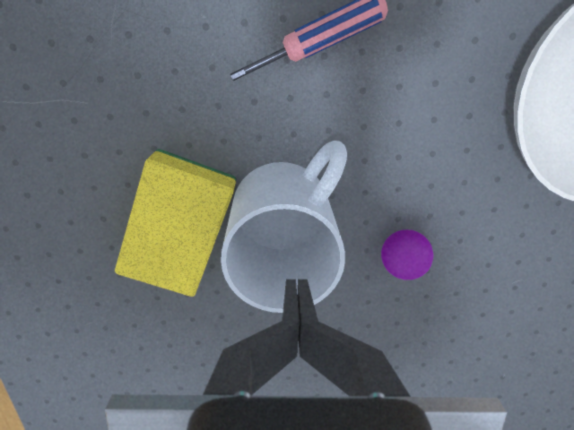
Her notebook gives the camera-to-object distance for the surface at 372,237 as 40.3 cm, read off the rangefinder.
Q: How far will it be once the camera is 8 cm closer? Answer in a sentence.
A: It works out to 32.3 cm.
